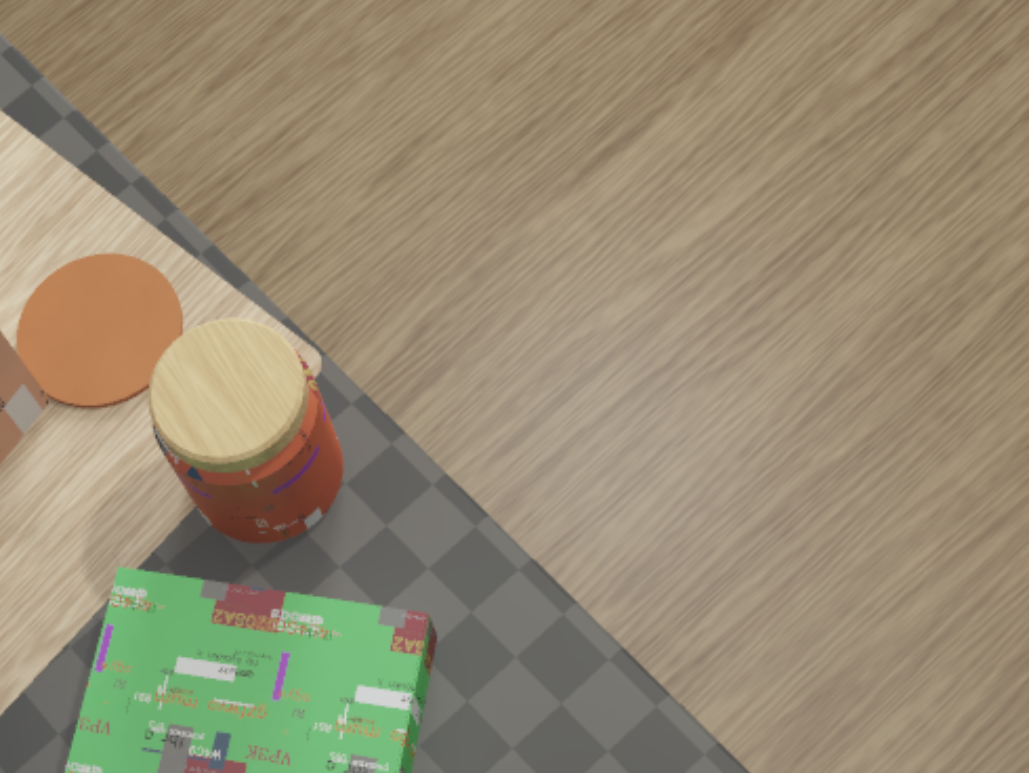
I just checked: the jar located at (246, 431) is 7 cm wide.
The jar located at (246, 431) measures 7 cm across.
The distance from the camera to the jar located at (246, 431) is 76 cm.
